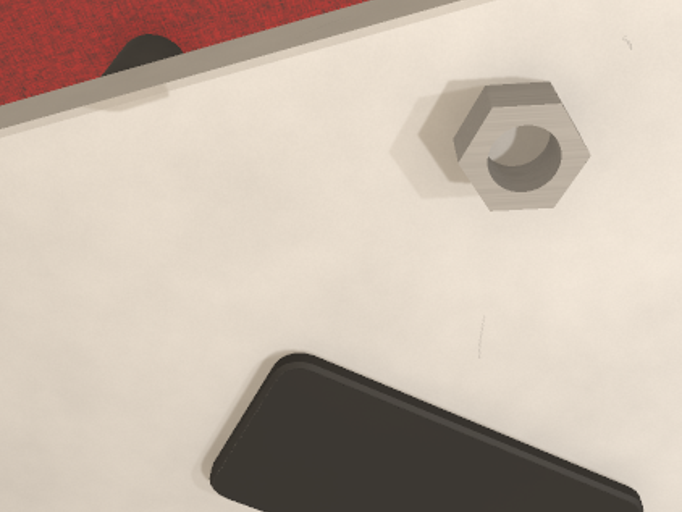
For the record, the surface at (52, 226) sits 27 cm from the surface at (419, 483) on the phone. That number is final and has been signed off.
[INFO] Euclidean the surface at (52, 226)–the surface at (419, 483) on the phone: 27 cm.
